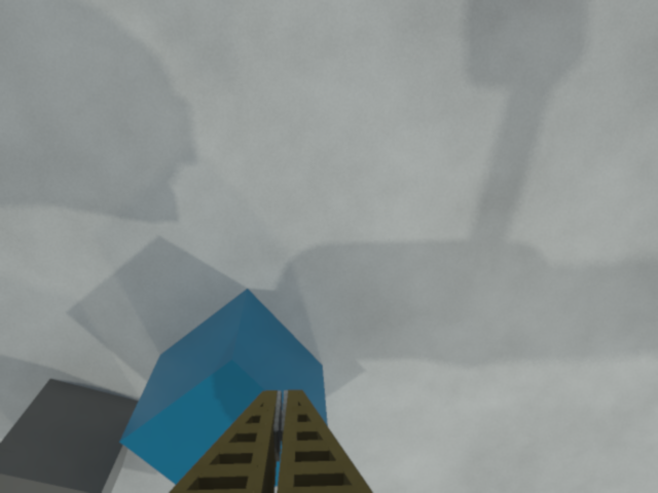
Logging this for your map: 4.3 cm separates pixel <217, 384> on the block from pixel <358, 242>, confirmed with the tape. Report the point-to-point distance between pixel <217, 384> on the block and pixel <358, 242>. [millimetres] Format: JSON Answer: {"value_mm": 43}
